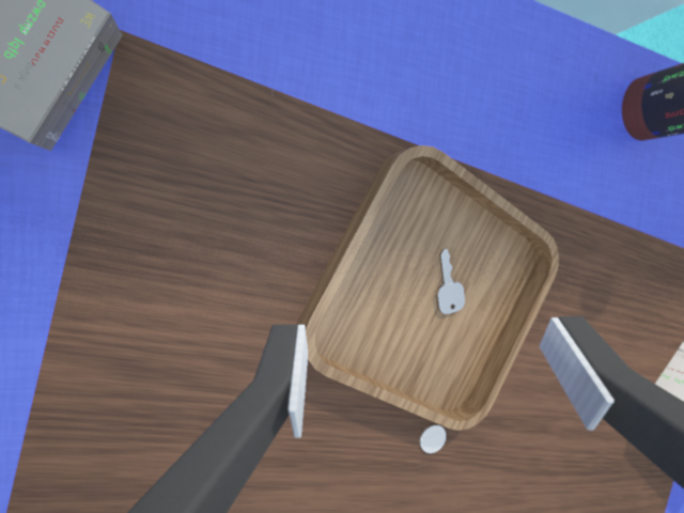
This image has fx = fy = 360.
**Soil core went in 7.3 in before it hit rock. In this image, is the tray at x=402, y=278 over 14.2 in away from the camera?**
no

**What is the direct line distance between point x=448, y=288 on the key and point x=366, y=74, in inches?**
5.9 in

